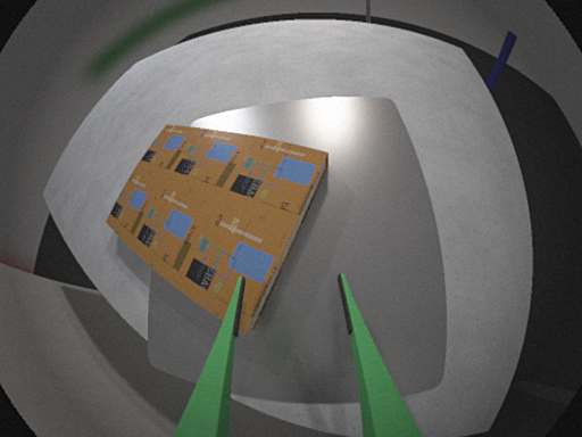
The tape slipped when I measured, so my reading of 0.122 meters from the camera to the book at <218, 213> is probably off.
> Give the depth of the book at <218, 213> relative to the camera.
0.167 meters.
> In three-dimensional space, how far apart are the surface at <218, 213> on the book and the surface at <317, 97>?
0.188 meters.
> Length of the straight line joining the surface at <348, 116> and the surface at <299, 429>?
0.807 meters.
